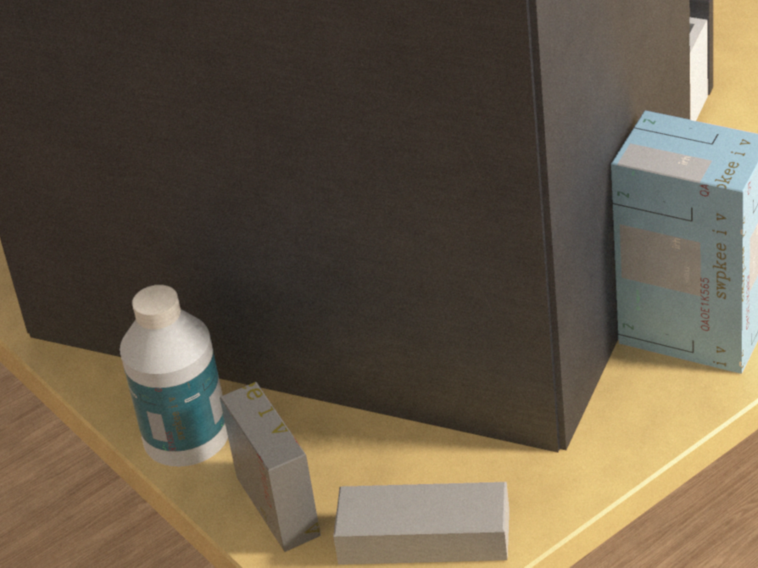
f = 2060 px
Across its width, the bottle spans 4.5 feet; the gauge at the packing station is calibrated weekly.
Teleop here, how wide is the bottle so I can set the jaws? About 0.2 feet, going by the photo. Is 4.5 feet a typo?
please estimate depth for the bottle 4.6 feet
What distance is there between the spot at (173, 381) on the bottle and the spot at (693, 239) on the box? 1.2 feet
